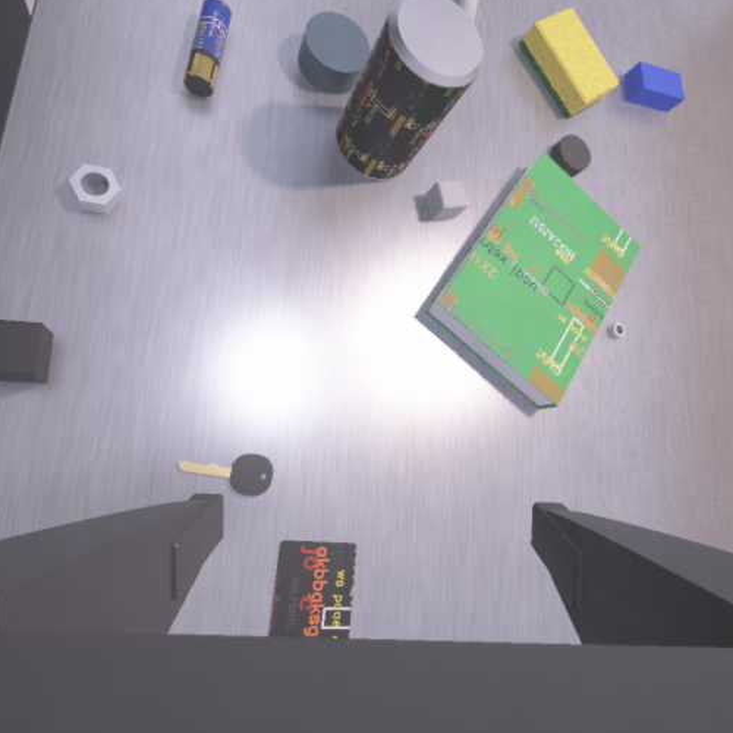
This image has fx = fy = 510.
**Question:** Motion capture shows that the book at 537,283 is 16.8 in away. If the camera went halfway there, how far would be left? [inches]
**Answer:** 8.4 in.

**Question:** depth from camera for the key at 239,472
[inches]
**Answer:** 13.5 in.

